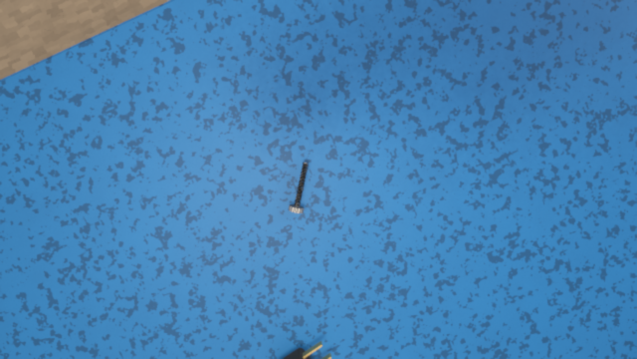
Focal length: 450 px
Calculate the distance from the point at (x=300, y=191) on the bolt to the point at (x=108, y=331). 19.6 cm
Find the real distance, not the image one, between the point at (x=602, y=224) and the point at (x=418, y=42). 20.9 cm
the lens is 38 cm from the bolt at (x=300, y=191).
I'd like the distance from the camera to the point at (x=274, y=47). 37 cm
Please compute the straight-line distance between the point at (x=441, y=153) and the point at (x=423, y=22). 10.8 cm
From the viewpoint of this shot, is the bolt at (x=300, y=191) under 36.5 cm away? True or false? false
